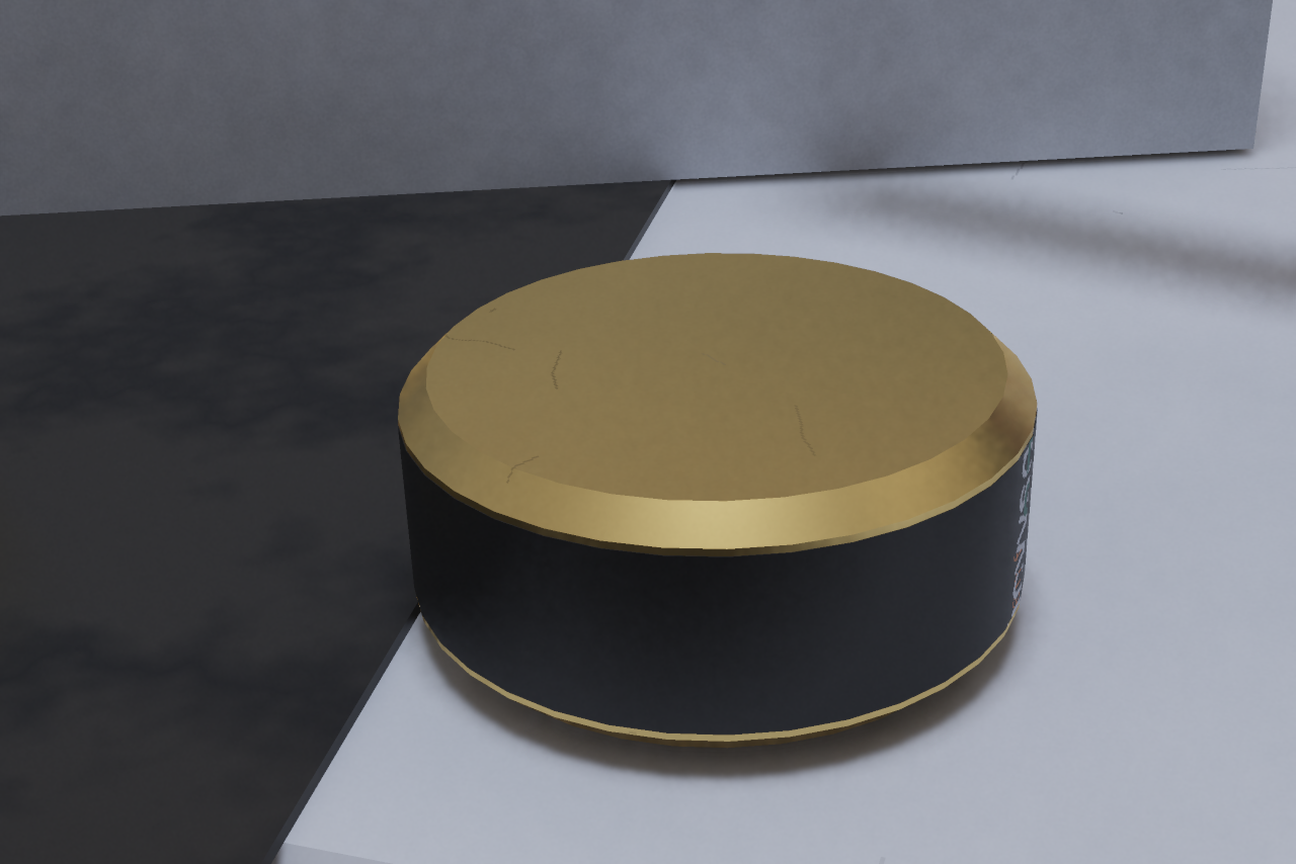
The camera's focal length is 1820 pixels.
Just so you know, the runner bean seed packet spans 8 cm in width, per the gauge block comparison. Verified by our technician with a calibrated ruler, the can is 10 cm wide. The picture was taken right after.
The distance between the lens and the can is 26 cm.
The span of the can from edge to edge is 10 cm.
